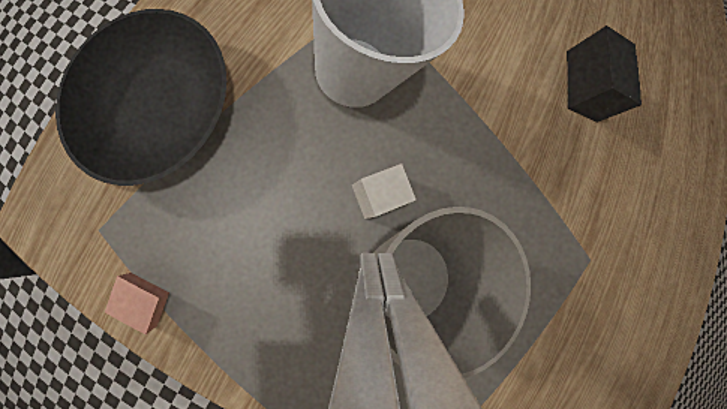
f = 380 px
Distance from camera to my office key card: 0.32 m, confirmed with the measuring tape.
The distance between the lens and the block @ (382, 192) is 0.23 m.
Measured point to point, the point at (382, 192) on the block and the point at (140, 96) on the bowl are 0.18 m apart.
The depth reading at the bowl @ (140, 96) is 0.22 m.
